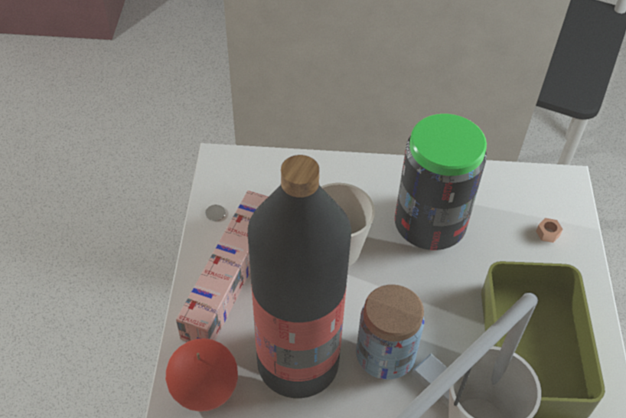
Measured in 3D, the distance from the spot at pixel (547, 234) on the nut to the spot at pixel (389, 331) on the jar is 11 inches.
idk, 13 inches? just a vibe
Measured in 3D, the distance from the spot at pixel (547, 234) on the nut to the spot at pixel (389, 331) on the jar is 11 inches.
